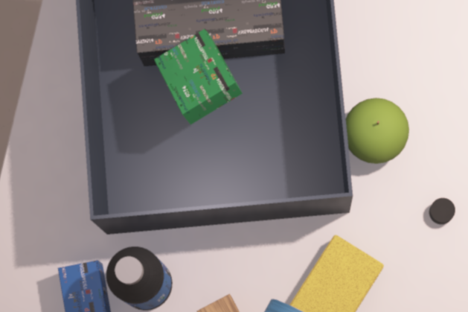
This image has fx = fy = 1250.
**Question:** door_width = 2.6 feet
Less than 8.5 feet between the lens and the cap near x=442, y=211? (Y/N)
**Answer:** Y.

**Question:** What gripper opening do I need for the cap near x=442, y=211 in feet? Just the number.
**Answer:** 0.1

